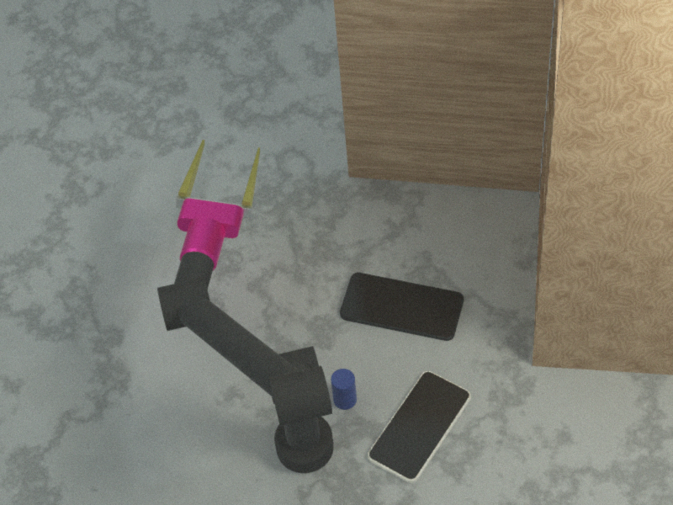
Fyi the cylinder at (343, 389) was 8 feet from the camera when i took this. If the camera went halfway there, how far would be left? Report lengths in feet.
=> 4 feet
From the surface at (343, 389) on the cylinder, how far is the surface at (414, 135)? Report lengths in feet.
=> 1.5 feet
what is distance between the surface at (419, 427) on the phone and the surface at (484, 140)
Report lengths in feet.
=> 1.6 feet
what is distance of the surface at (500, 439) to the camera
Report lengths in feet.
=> 8 feet
